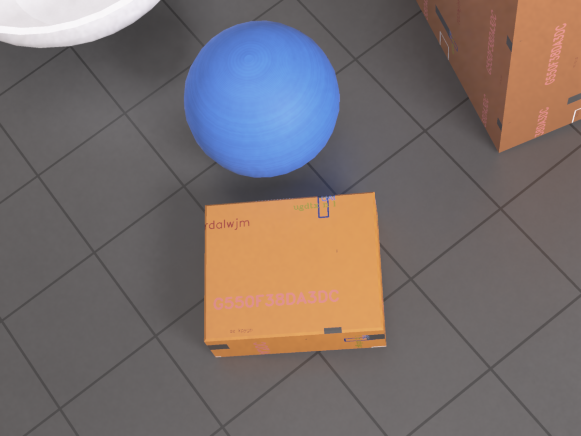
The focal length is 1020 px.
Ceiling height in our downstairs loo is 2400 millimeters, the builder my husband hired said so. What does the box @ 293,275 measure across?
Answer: 61 millimeters
